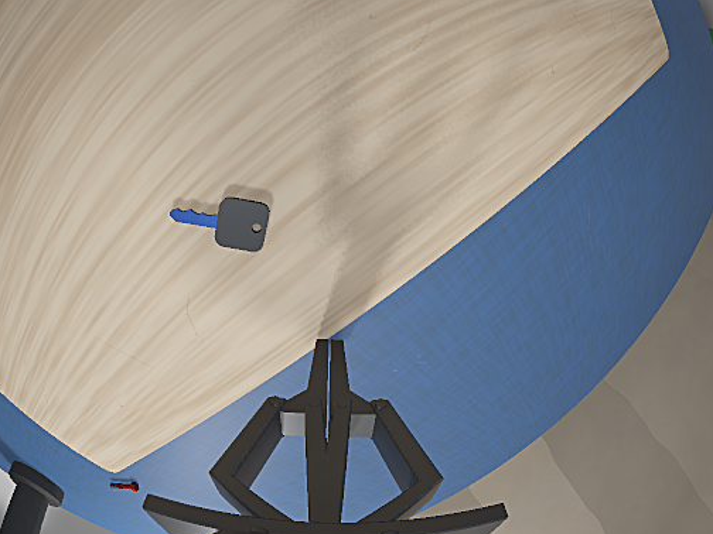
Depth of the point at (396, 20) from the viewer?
99 mm

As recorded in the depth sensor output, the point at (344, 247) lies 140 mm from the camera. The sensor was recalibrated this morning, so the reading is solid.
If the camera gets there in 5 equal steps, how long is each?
28 mm

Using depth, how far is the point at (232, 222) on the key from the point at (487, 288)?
146 mm

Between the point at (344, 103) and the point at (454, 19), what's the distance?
71 mm

